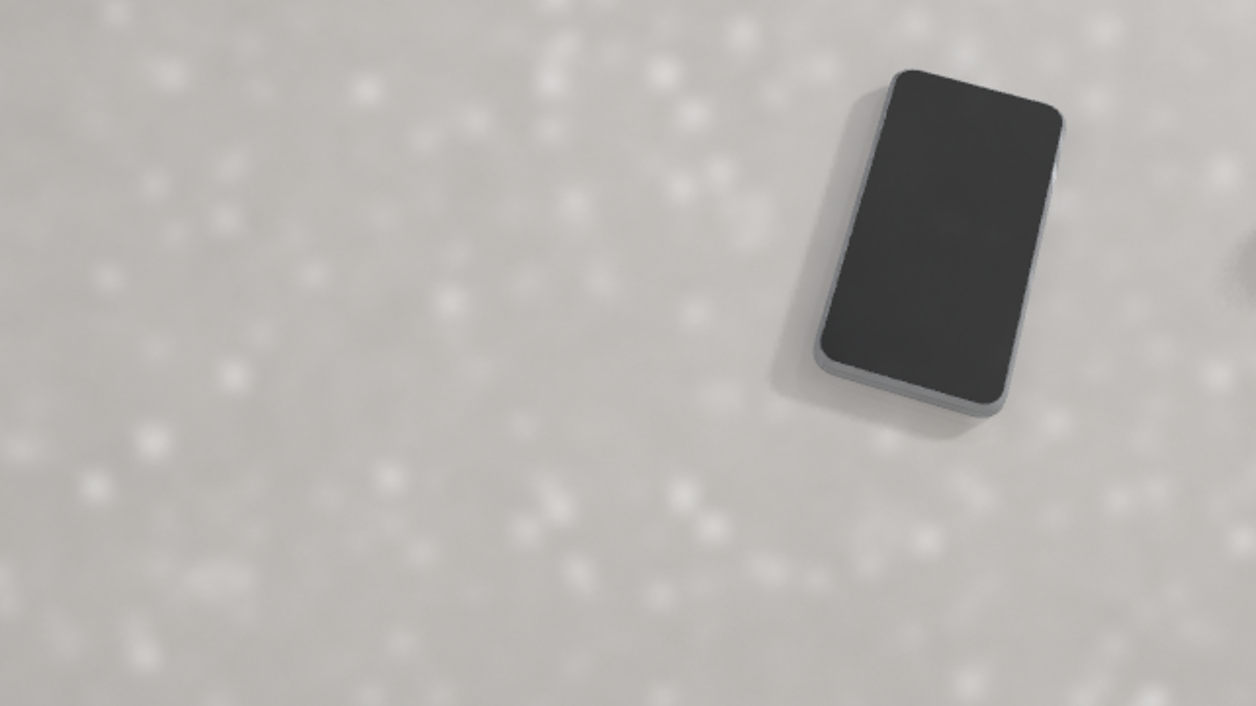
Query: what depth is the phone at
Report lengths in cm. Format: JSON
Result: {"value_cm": 77.4}
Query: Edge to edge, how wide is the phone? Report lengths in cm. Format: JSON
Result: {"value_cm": 7.1}
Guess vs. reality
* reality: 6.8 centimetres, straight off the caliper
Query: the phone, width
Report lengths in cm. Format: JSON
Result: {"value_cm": 6.8}
